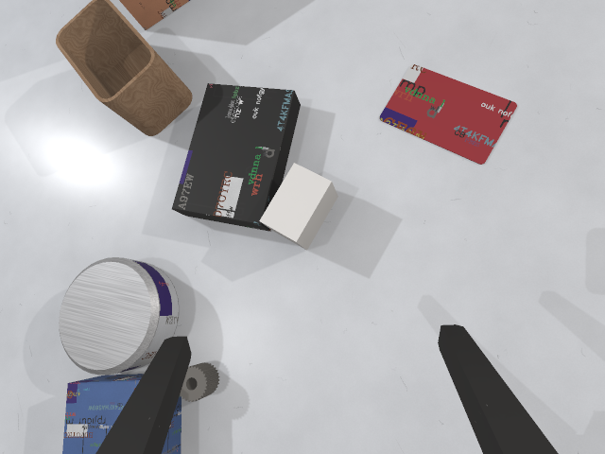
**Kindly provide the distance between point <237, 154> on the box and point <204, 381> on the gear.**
6.6 inches

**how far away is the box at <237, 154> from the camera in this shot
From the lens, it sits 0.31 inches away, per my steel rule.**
It looks closer to 11.5 inches, so I'd double-check that 0.31 inches.

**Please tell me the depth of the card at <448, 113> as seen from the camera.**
11.2 inches

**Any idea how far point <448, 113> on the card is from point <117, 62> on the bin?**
12.2 inches

